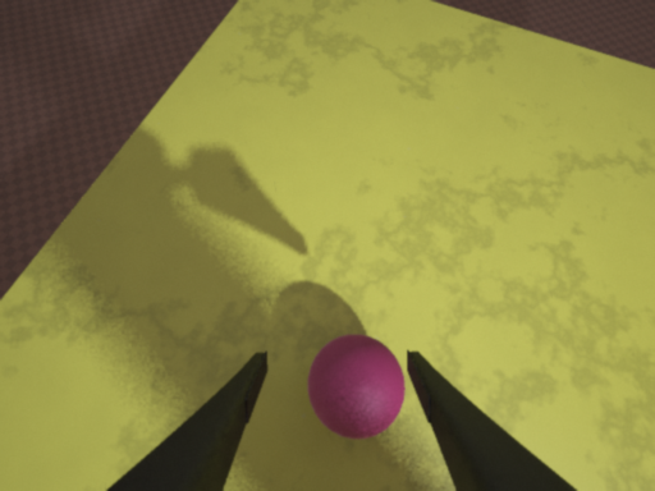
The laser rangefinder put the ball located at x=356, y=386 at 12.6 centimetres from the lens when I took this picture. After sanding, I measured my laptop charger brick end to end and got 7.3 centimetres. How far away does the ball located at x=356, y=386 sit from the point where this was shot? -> 12.6 centimetres
